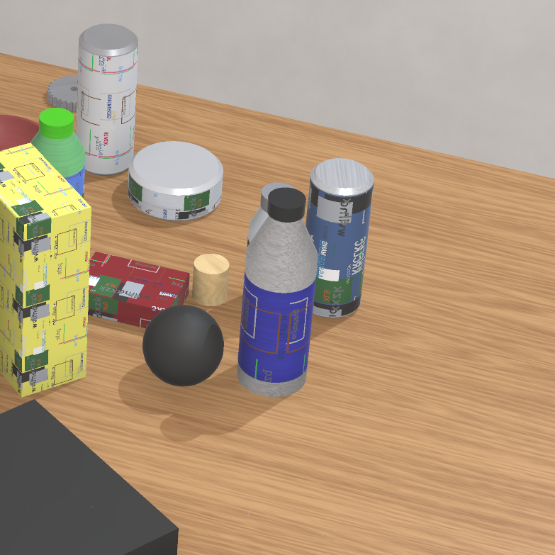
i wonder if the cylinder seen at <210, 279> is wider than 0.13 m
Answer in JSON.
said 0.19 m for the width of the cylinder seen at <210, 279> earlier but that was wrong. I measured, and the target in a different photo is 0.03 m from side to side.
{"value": false}
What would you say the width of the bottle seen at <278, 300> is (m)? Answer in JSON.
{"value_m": 0.06}
